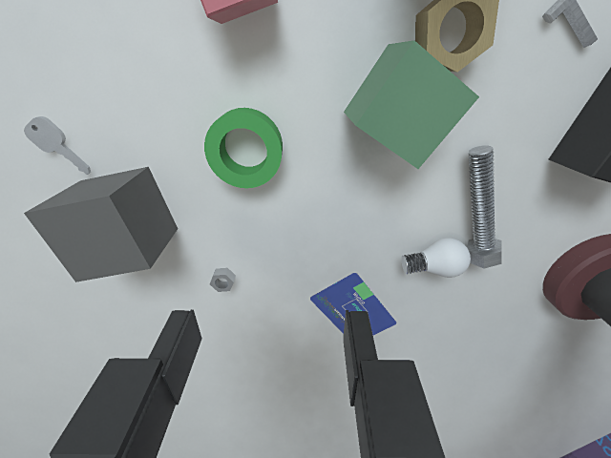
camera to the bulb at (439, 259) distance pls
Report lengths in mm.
242 mm
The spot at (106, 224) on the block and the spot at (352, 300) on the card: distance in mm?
216 mm
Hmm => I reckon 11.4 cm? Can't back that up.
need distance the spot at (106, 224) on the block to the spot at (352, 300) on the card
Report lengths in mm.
216 mm
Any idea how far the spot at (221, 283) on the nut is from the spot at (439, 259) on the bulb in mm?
192 mm
